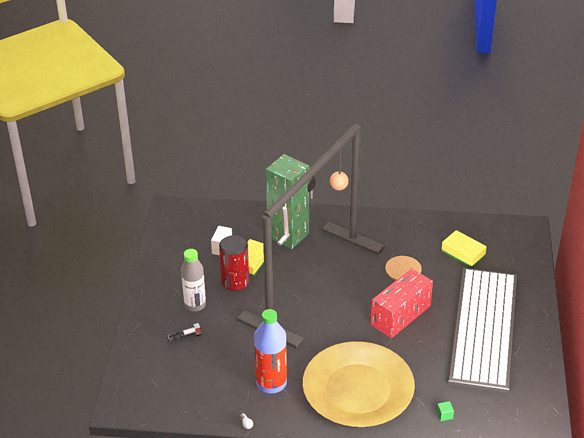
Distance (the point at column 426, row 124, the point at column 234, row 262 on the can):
1.84m
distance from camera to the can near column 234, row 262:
2.69m
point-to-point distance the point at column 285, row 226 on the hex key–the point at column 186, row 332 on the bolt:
0.34m
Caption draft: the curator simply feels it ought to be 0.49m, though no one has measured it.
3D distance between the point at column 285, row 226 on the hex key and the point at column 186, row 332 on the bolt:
0.34m
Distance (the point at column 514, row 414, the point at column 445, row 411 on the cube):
0.15m
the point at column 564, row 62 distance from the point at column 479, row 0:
0.42m
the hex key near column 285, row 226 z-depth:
2.53m
